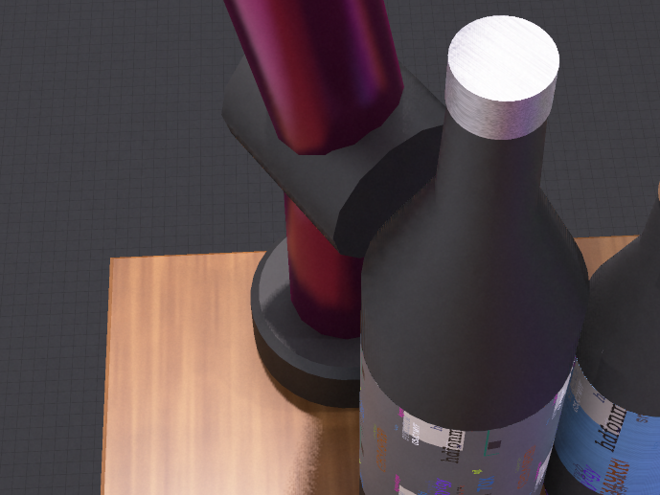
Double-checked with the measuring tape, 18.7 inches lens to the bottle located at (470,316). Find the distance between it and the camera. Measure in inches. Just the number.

18.7

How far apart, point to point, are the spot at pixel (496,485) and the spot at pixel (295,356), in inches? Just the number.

5.4

